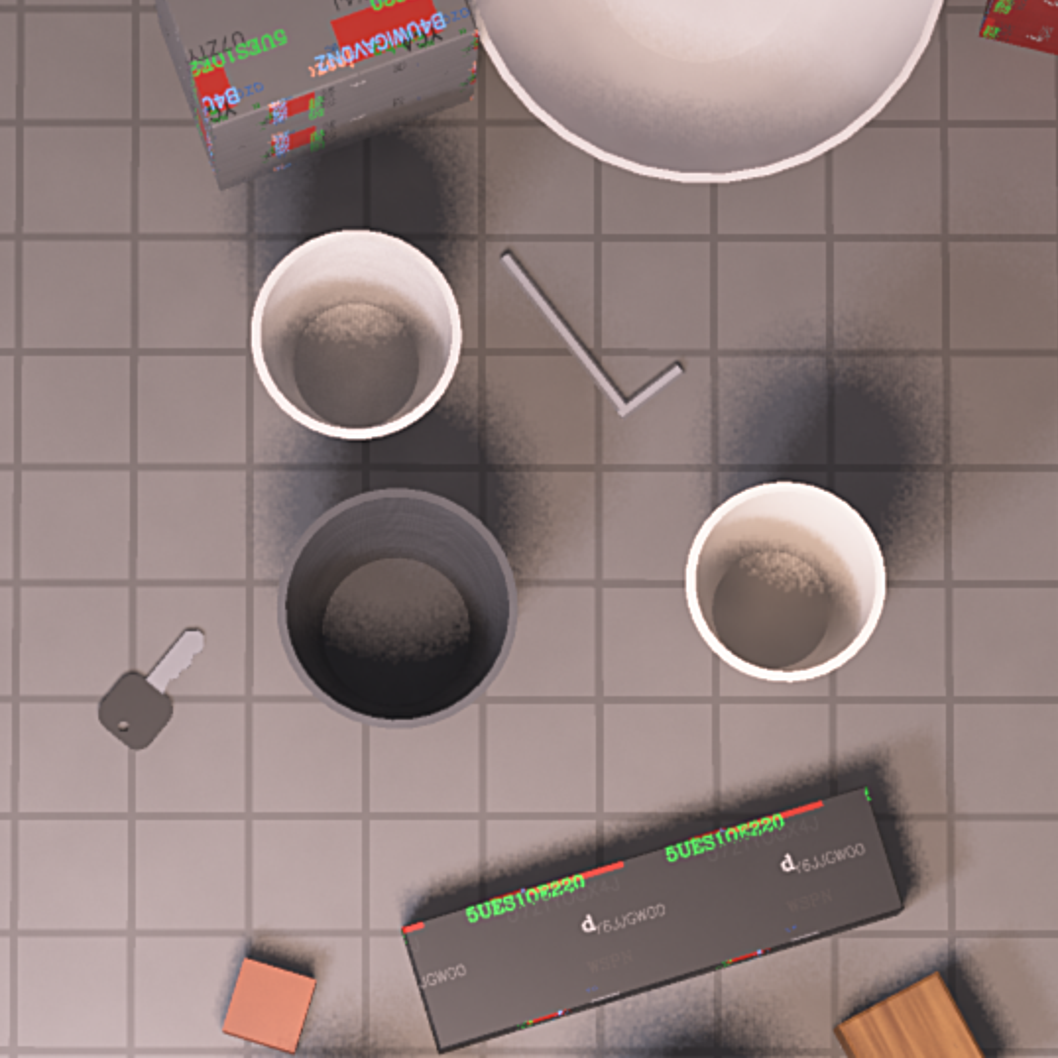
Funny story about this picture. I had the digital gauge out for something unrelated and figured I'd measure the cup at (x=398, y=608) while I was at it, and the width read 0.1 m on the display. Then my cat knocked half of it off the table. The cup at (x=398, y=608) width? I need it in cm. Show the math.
Physical size = 10.0 cm (from the question)
Answer: 10.0 cm
